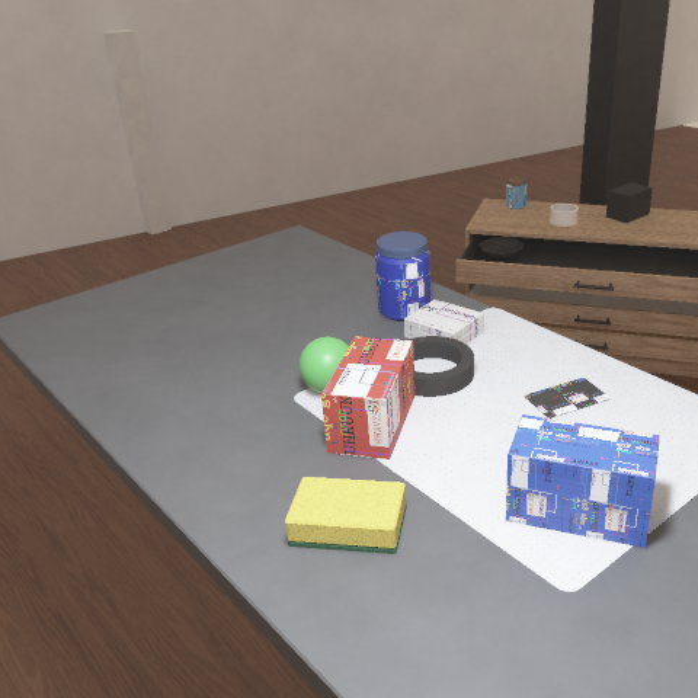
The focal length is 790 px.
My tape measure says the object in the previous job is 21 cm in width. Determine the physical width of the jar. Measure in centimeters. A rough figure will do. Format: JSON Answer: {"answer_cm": 7}
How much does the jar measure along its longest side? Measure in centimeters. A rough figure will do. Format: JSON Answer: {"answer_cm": 12}
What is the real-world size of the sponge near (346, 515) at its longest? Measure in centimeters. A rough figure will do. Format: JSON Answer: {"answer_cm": 10}
